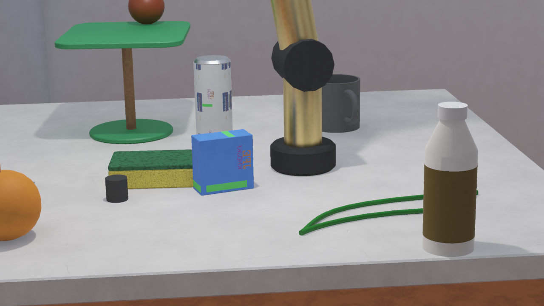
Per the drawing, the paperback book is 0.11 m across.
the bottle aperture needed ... 0.054 m
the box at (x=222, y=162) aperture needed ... 0.076 m
